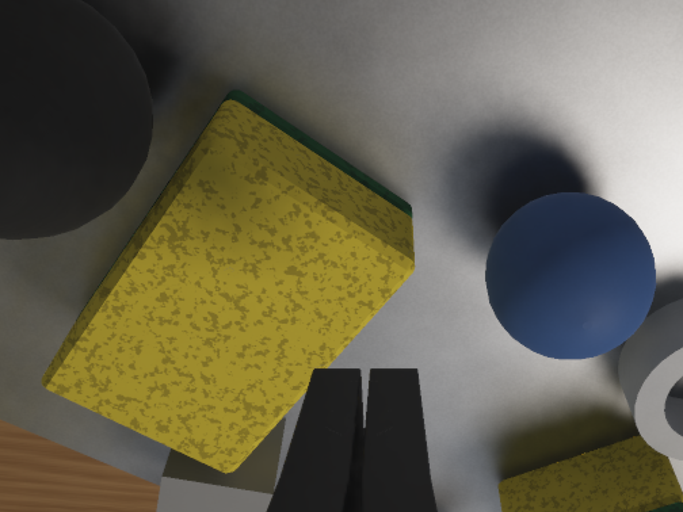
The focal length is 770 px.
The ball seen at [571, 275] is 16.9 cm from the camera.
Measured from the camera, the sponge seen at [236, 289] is 18.4 cm away.
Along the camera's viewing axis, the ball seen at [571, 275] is 16.9 cm out.
